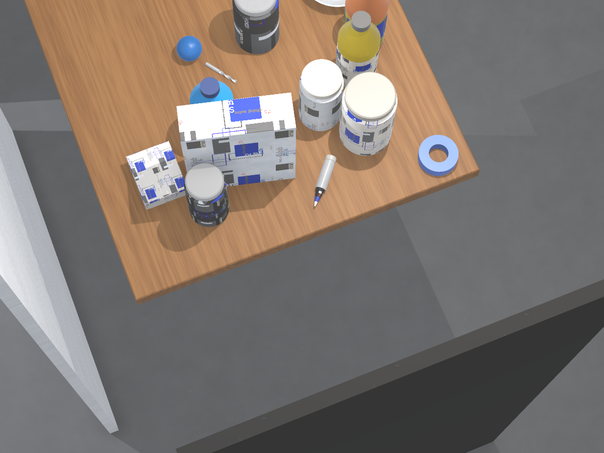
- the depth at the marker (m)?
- 2 metres
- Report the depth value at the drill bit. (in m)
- 2.1 metres
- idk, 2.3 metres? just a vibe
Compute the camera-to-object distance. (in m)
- 2.1 metres
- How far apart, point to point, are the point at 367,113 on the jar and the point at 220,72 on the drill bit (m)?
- 0.3 metres
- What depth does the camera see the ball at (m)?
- 2.1 metres
